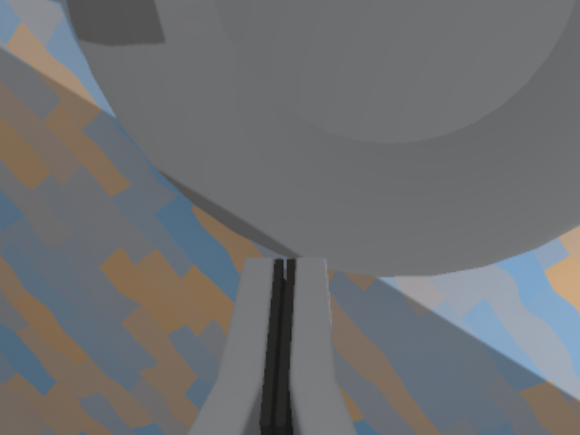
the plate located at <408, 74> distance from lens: 21 cm
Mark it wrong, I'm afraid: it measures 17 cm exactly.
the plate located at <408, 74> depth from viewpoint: 17 cm
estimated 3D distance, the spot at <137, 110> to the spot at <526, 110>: 11 cm
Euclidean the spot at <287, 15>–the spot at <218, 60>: 2 cm
